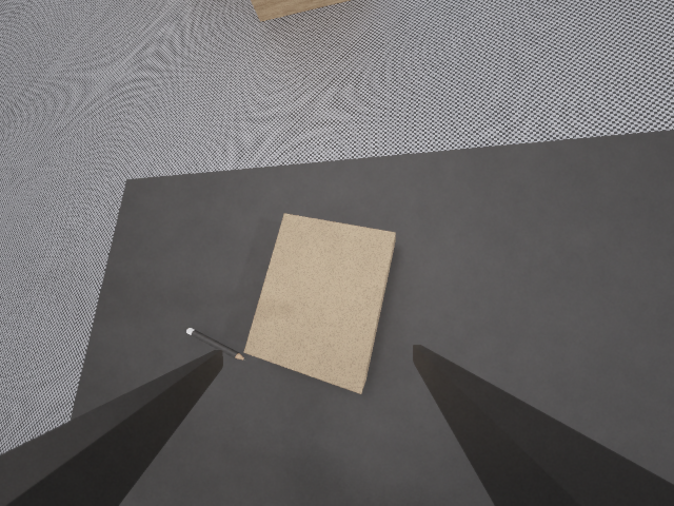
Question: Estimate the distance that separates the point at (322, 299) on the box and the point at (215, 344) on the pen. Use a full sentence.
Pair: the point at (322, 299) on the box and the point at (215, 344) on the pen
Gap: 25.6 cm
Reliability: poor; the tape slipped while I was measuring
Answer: The straight-line distance between the point at (322, 299) on the box and the point at (215, 344) on the pen is 16.1 cm.

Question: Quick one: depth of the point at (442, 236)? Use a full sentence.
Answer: The camera sees the point at (442, 236) at a depth of 27.5 cm.

